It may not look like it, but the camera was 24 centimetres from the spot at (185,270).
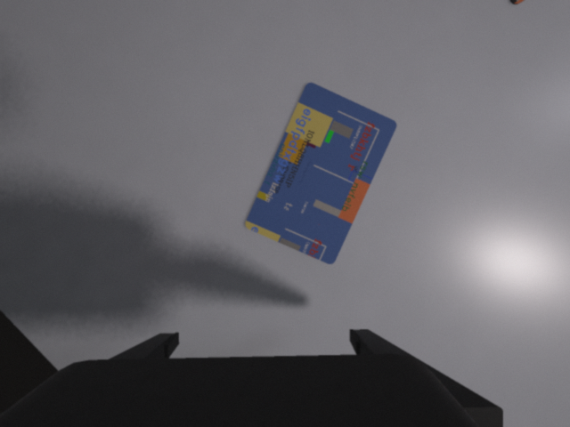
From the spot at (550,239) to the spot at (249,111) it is 24 centimetres.
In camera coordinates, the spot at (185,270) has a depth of 24 centimetres.
